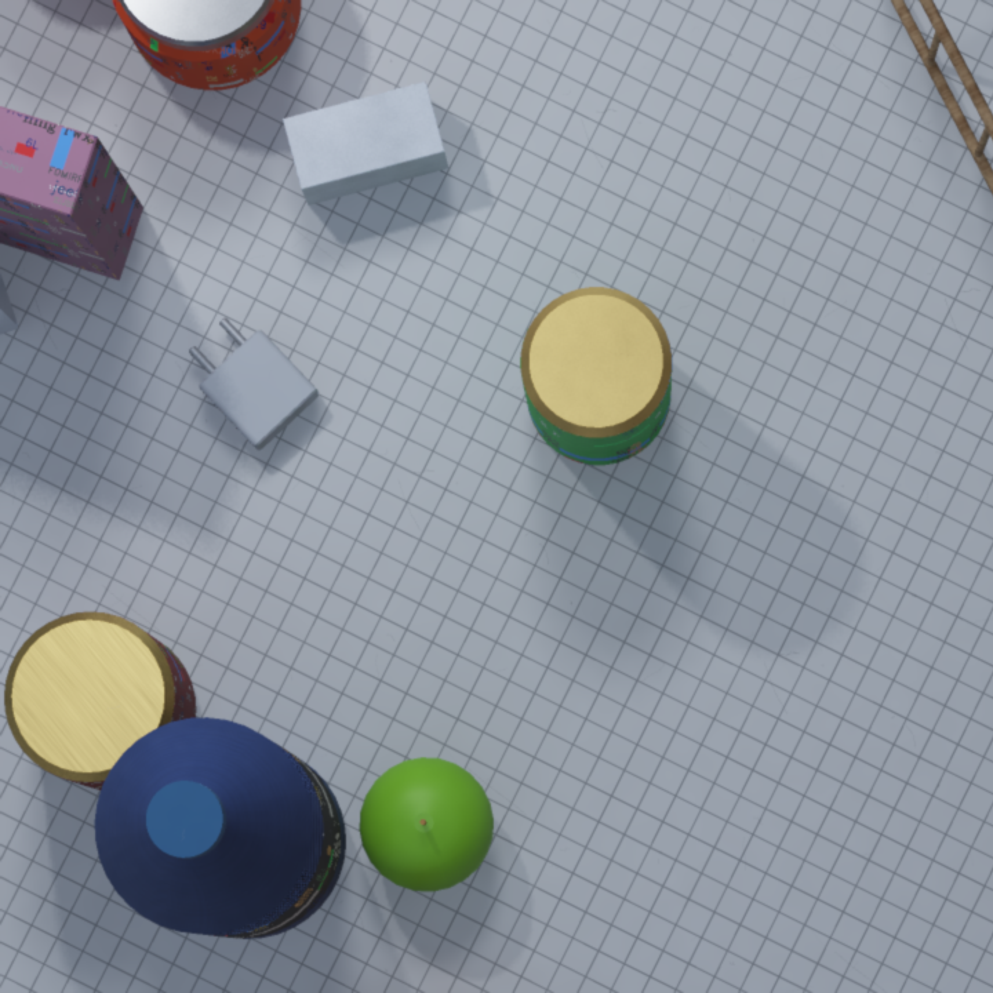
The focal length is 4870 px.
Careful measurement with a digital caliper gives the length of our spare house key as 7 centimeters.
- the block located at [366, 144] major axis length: 7 centimeters
